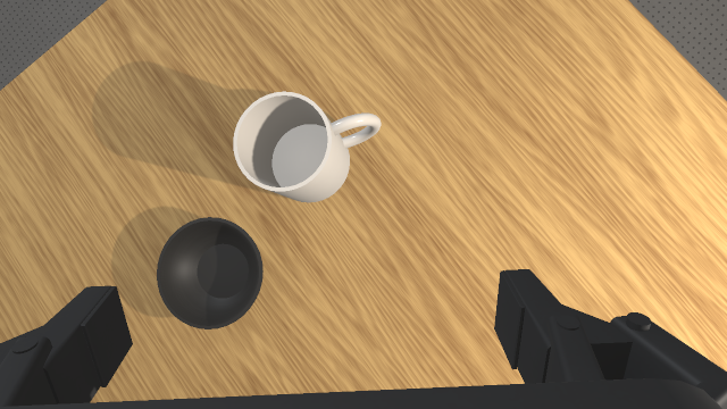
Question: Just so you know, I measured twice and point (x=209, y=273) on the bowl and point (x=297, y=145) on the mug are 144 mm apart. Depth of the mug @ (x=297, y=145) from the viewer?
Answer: Around 439 mm

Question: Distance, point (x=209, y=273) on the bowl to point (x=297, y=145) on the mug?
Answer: 144 mm

